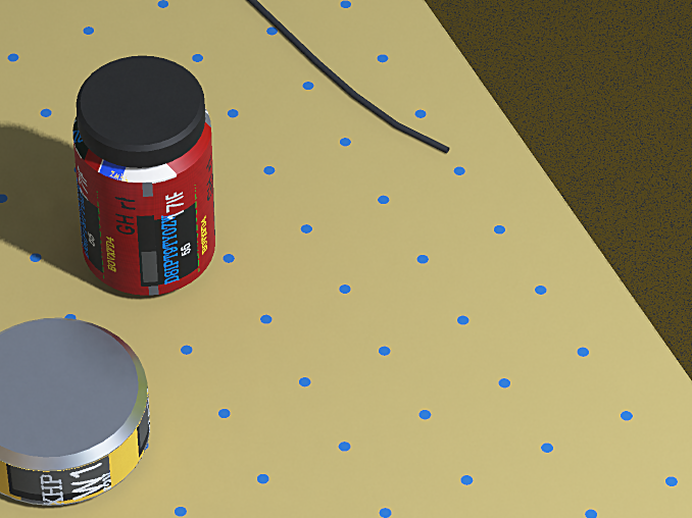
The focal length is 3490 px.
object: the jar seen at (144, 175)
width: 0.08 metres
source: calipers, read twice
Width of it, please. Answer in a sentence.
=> For the jar seen at (144, 175), the width is 0.08 metres.
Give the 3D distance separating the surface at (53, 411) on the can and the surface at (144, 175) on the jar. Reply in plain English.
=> Straight-line distance, the surface at (53, 411) on the can to the surface at (144, 175) on the jar: 0.15 metres.
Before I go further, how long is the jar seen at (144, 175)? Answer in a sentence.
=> The true length of the jar seen at (144, 175), not its pixel size, is 0.15 metres.
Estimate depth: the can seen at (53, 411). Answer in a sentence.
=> The distance between the lens and the can seen at (53, 411) is 2 metres.
